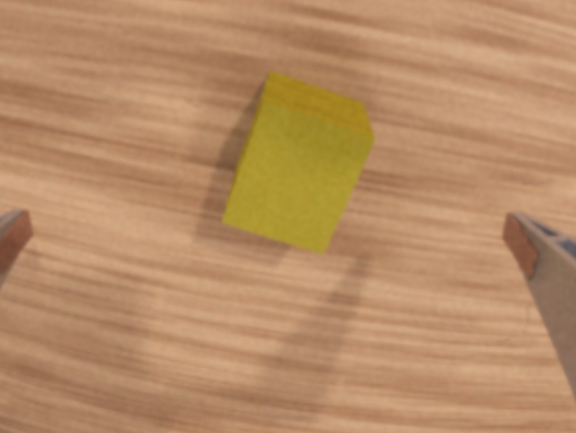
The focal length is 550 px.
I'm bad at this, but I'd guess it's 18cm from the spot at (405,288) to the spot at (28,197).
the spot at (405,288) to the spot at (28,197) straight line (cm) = 14.1
